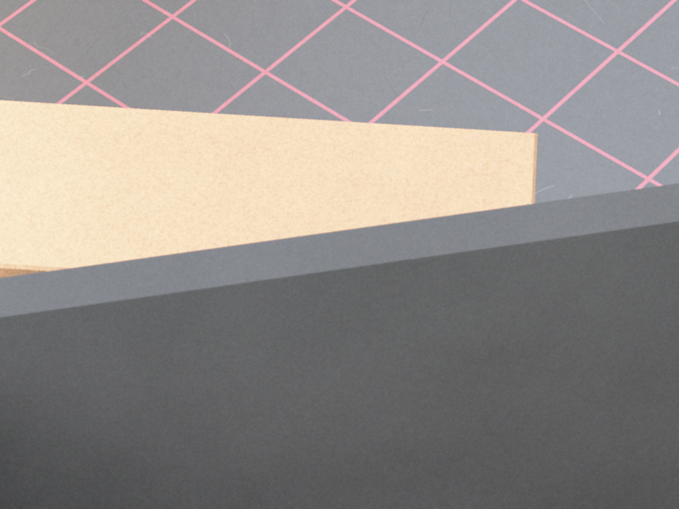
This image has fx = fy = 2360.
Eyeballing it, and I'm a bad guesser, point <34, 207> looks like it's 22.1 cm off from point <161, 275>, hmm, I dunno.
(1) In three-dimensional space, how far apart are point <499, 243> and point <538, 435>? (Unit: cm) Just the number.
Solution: 5.8
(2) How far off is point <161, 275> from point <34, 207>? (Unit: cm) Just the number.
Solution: 19.4
